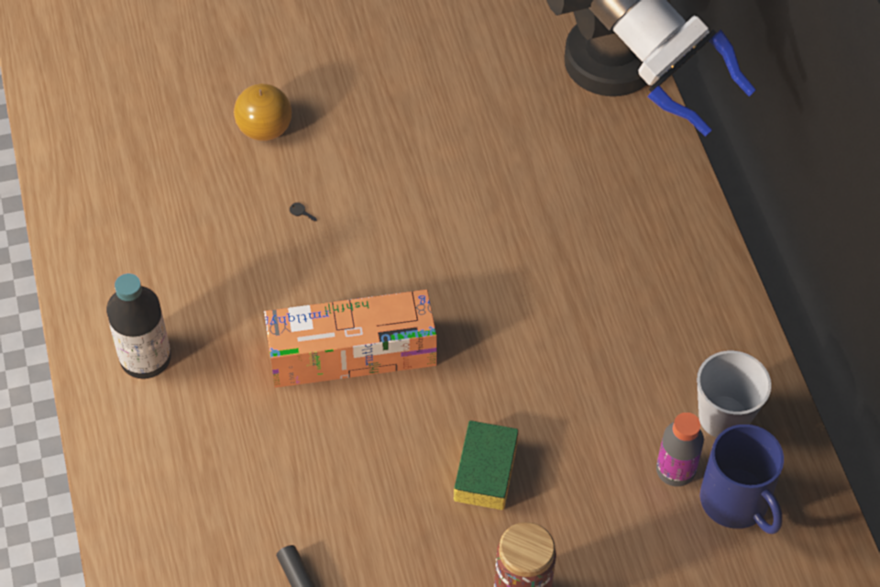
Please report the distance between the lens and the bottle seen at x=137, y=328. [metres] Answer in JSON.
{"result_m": 2.1}

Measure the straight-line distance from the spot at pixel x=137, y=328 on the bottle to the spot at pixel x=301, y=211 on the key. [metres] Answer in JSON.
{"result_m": 0.33}

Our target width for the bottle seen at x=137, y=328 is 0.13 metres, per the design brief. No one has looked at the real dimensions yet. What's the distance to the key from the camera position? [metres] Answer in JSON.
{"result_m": 2.33}

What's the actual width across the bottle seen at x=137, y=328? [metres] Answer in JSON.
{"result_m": 0.06}

